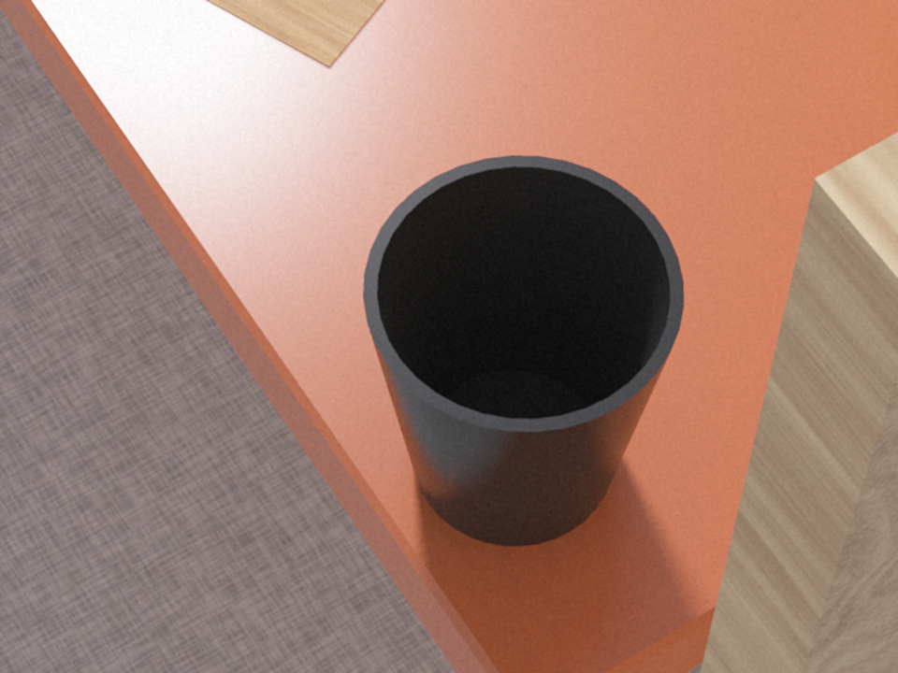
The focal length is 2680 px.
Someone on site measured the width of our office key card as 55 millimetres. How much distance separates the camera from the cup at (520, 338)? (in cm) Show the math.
Actual size ≈ 6.7 cm
Edges: (363, 276), (646, 405)
Size in the image = √((646 - 363)² + (405 - 276)²) = 311 px
Depth = focal length × actual size / size in the image = 2680 × 6.7 / 311 = 57.7 cm
